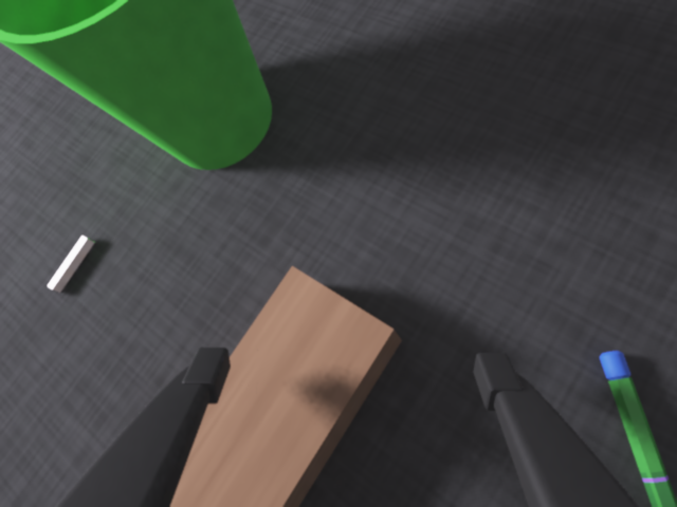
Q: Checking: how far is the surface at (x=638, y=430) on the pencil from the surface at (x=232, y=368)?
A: 5.4 inches
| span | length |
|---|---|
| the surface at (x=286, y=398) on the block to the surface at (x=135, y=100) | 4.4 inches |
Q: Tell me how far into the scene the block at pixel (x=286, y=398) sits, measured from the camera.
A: 5.7 inches
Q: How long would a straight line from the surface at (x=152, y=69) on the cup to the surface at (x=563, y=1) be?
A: 6.8 inches
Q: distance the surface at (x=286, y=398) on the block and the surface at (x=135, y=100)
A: 4.4 inches
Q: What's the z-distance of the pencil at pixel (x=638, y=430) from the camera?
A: 5.3 inches
